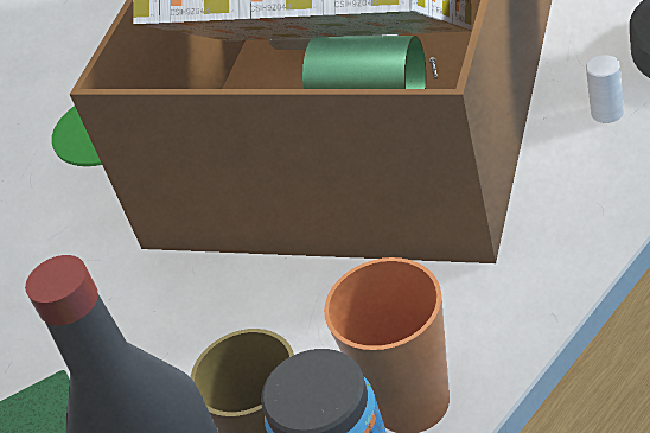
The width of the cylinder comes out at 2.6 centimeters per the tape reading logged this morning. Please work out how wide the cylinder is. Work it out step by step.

True size ≈ 2.6 cm (your figure)
So the width is 2.6 cm.
